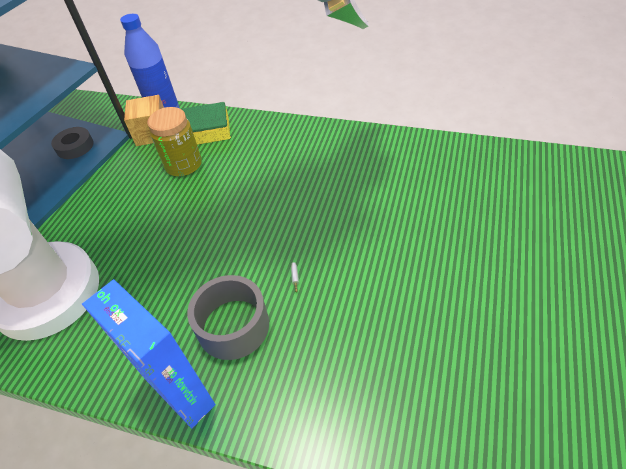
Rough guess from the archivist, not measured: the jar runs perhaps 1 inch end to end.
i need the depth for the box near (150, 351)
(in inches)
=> 16 inches
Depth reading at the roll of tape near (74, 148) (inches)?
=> 33 inches
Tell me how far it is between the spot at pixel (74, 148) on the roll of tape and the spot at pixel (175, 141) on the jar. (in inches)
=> 8 inches
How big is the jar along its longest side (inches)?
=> 4 inches
